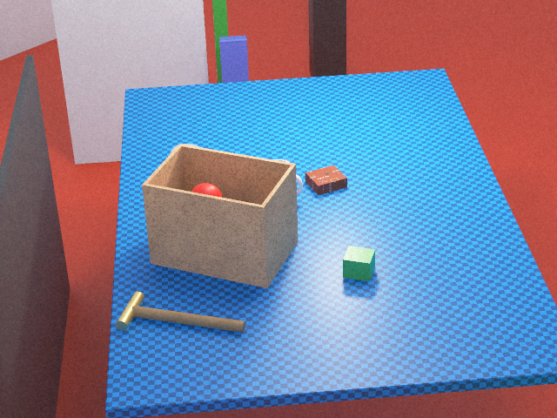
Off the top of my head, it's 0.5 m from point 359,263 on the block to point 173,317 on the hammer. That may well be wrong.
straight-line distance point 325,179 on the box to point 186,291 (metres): 0.5
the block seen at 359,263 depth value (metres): 2.6
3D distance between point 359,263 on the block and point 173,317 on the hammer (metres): 0.4
